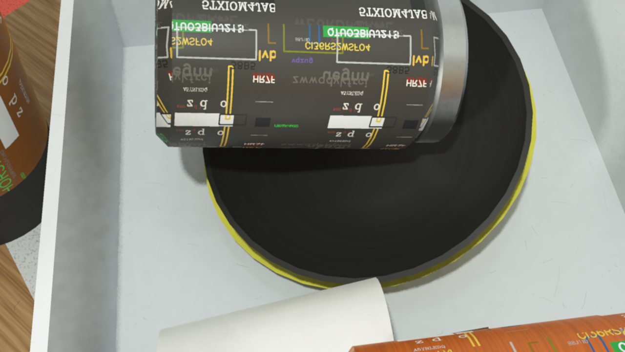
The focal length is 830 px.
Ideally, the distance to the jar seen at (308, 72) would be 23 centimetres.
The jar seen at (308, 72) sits 37.6 centimetres from the camera.
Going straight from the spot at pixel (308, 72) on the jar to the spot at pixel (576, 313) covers 19.6 centimetres.
